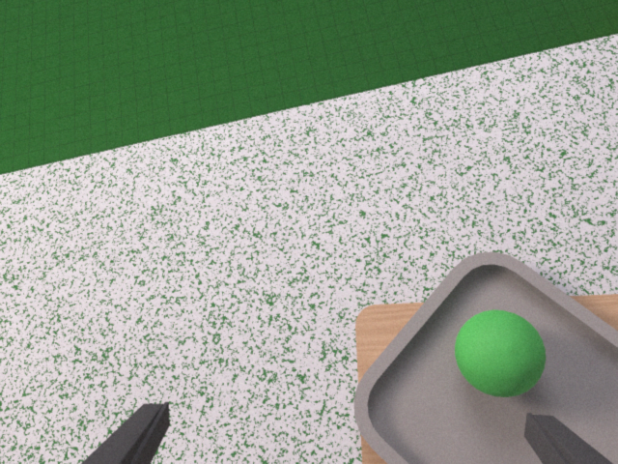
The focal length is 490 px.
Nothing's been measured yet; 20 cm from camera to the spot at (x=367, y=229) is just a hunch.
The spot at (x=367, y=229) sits 28 cm from the camera.
